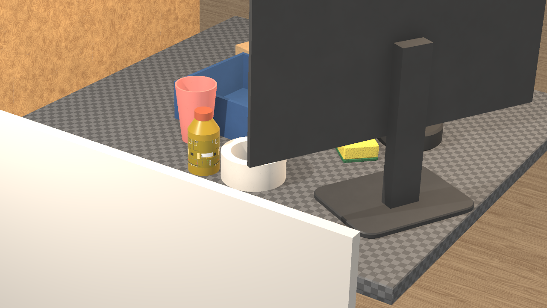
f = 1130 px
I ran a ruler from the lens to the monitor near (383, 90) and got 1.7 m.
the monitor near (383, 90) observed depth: 1.7 m.
